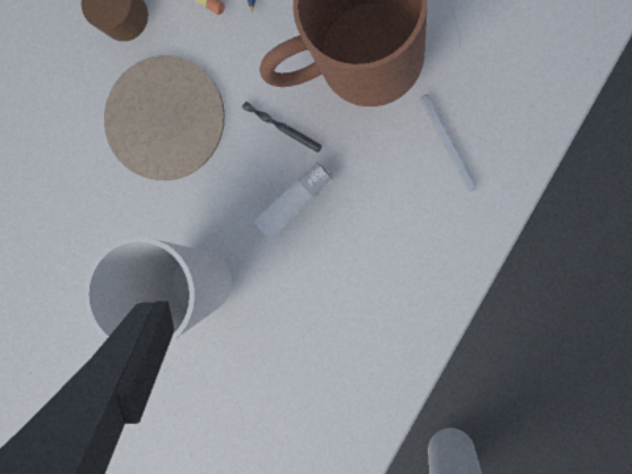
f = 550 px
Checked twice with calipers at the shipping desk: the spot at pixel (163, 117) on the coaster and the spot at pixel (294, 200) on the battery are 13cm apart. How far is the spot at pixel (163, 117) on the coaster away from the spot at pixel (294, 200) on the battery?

13cm

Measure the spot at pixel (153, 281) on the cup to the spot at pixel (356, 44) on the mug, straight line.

23.7cm

